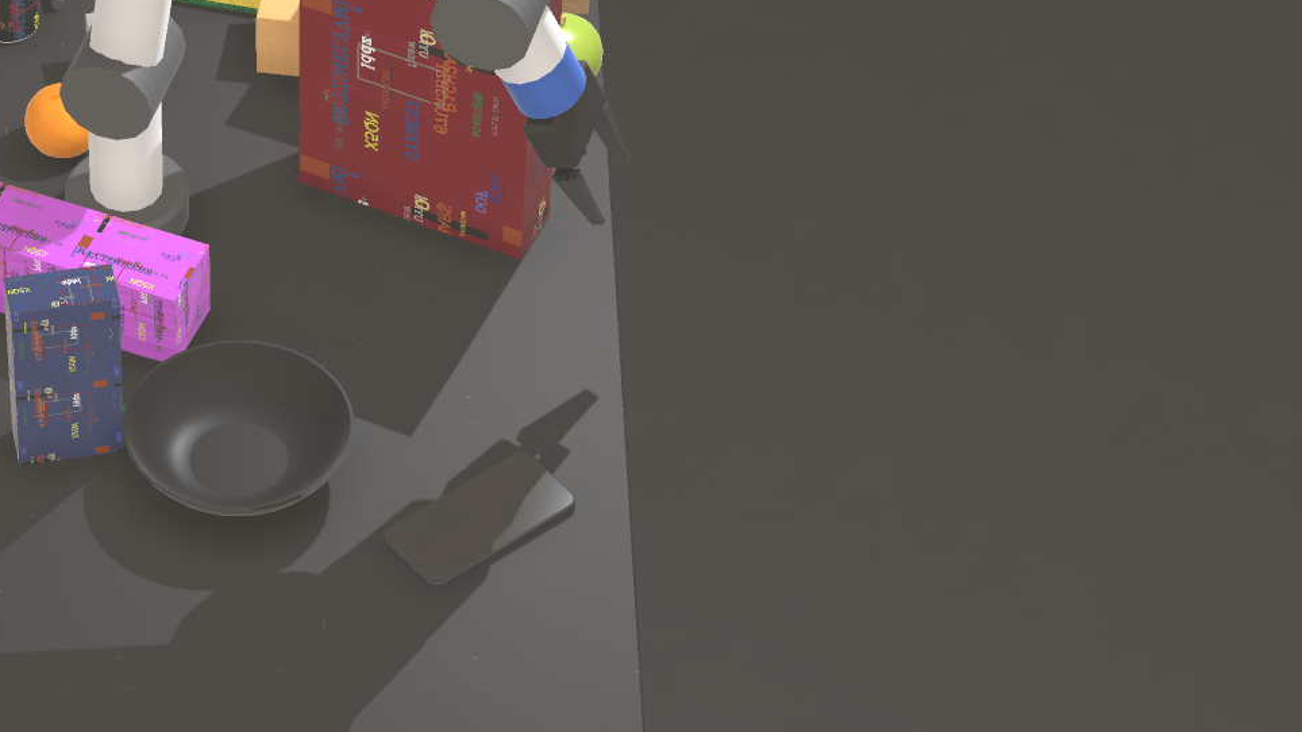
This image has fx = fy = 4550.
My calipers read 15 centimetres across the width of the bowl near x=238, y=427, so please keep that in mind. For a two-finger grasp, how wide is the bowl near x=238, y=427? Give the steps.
Actual size ≈ 15.0 cm (given)
Answer: 15.0 cm
